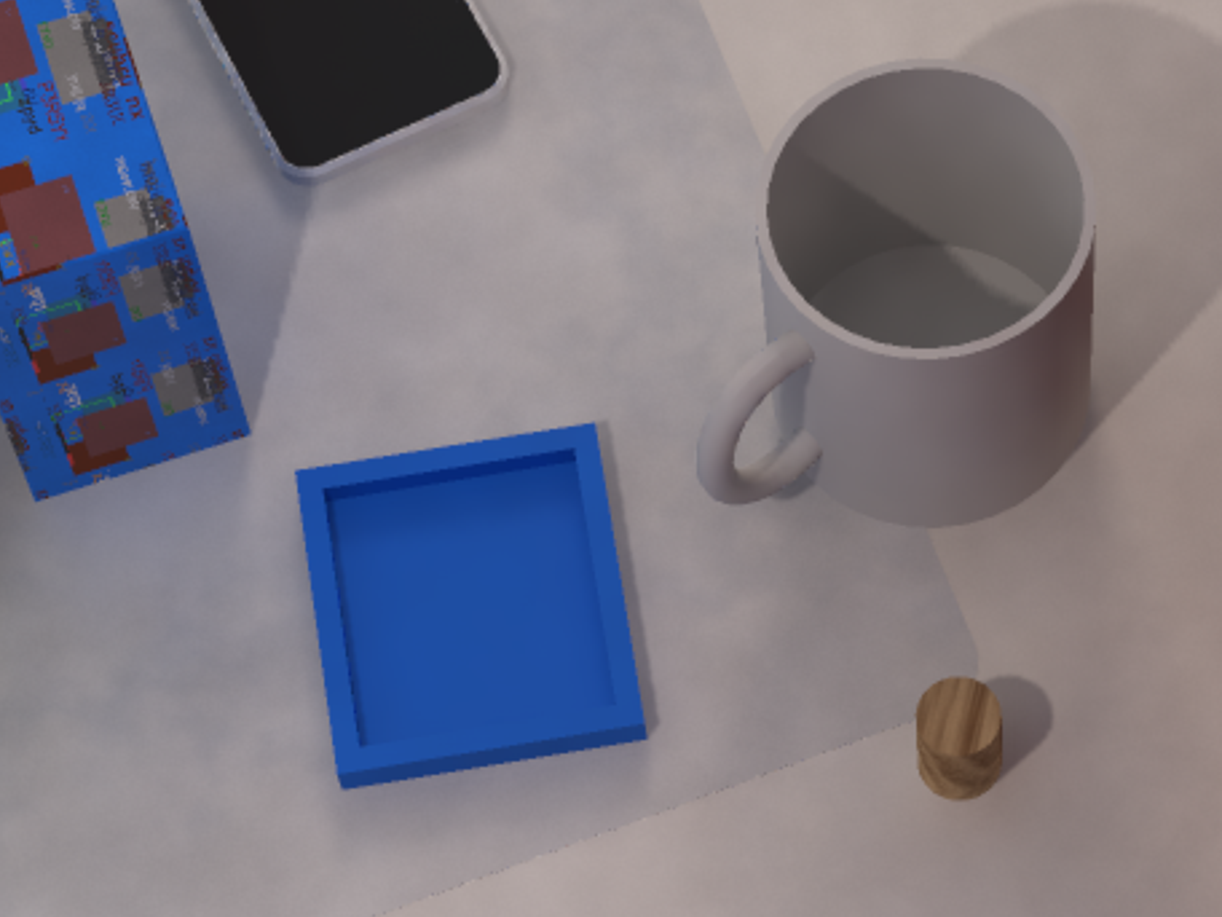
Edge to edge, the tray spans 0.08 m.
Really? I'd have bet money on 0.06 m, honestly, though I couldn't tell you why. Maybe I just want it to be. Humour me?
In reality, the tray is 0.08 m wide.
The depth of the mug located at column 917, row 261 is 1.44 m.
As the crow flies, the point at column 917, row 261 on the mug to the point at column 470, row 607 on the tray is 0.16 m.
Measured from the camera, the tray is 1.39 m away.
